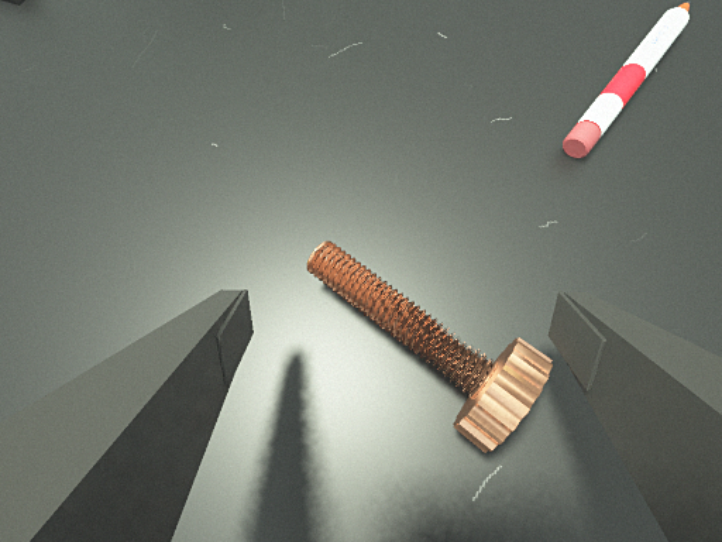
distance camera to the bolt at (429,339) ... 139 millimeters
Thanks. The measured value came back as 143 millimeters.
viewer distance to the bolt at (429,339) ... 143 millimeters
